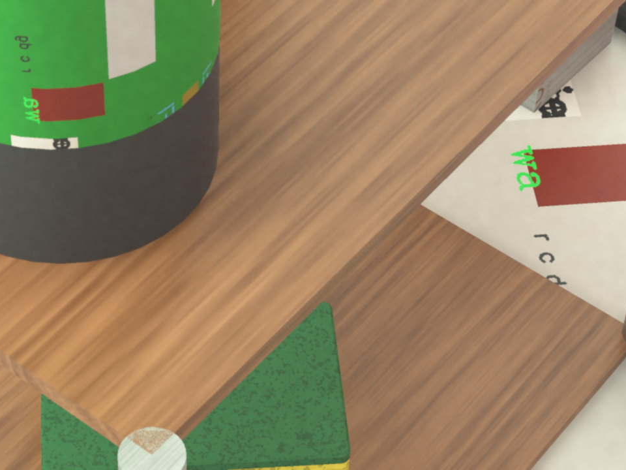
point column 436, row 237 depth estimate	31.6 inches.
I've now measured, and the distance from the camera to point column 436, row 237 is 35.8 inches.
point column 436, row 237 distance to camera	35.8 inches.
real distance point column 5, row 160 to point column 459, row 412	15 inches.
